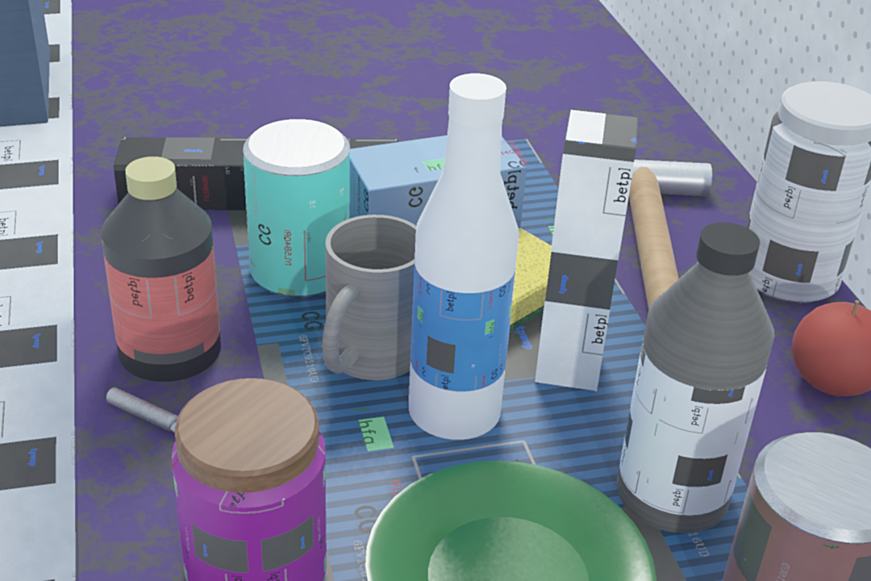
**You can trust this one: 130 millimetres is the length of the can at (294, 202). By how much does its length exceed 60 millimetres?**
Going by the figure you gave, it's 70 millimetres.

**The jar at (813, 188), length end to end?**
163 millimetres.

